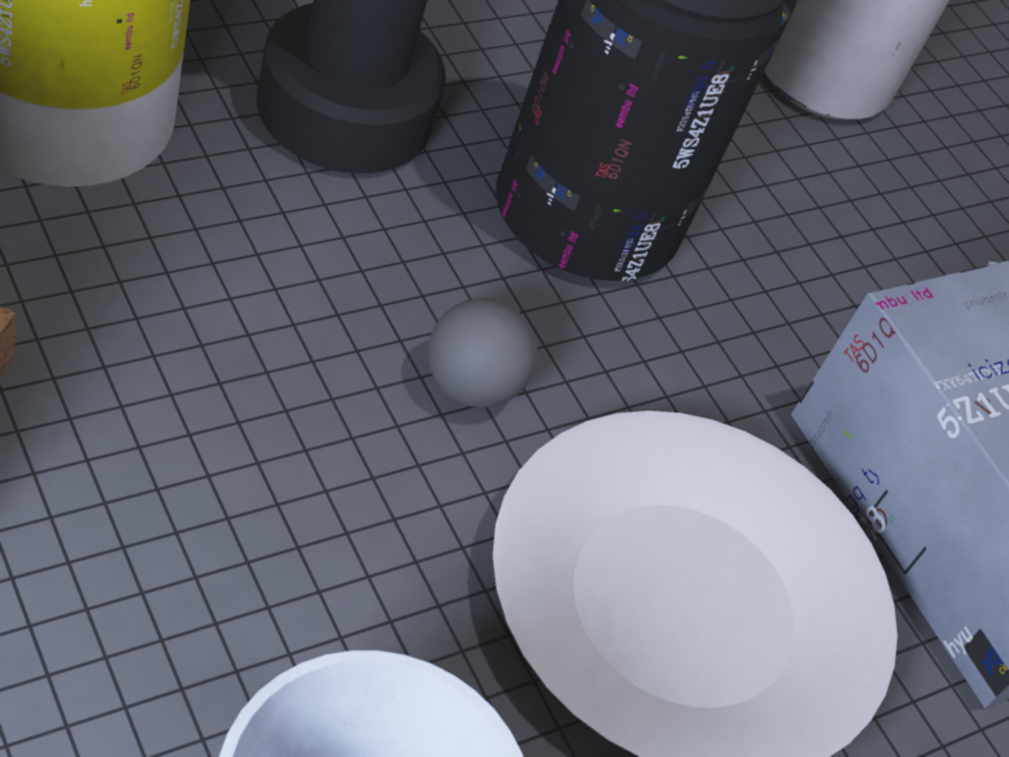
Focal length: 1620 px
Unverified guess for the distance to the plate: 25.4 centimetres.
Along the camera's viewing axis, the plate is 56.7 centimetres out.
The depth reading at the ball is 56.9 centimetres.
